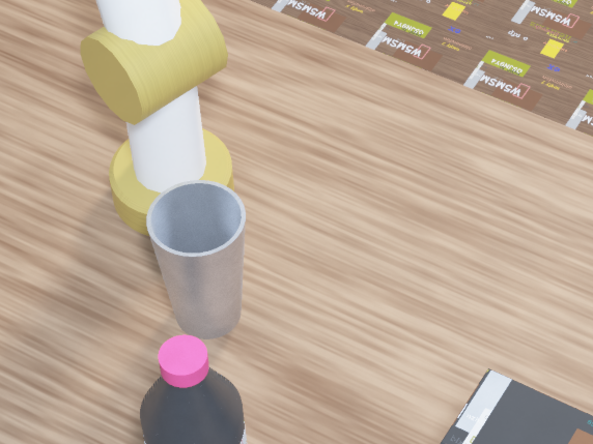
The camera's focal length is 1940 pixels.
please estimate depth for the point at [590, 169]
The point at [590, 169] sits about 1520 millimeters away.

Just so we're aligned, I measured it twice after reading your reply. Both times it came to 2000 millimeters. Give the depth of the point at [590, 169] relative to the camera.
2000 millimeters from the camera.

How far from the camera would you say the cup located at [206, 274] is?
1789 millimeters from the camera.

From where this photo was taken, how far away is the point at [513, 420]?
1524 millimeters from the camera.

